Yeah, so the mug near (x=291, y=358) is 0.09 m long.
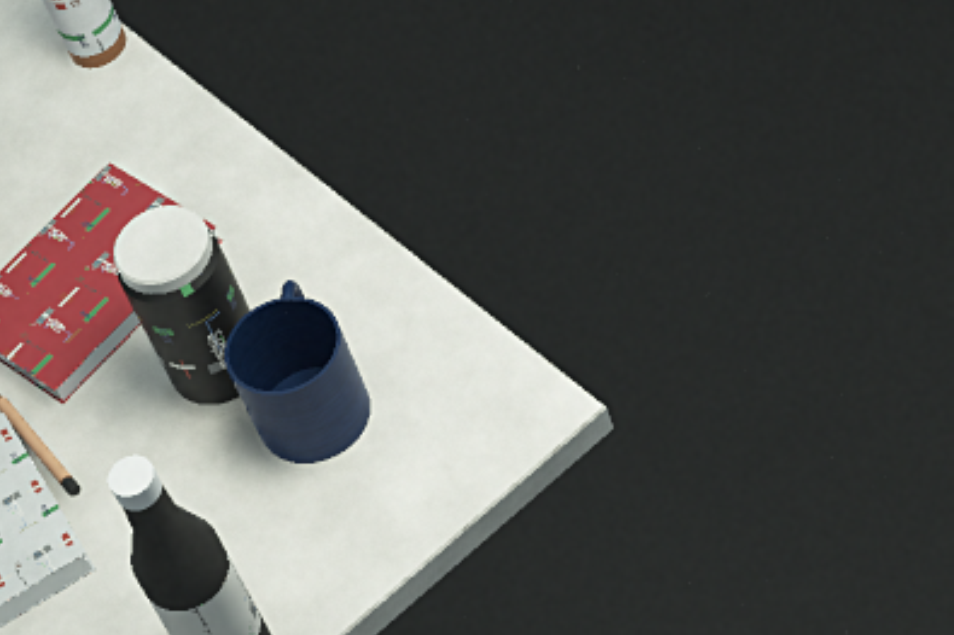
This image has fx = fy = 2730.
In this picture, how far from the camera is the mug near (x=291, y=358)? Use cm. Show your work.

Physical span = 9.0 cm, as given
Edges: (262, 305), (338, 456)
Span in pixels = √((338 − 262)² + (456 − 305)²) = 169 px
Distance = focal length × physical span / span in pixels = 2730 × 9.0 / 169 = 145.4 cm
